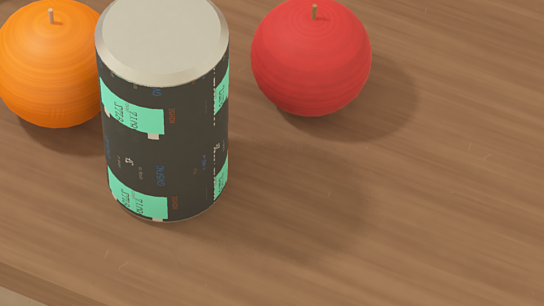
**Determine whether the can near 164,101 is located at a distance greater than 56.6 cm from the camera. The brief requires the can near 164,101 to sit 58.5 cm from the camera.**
Yep

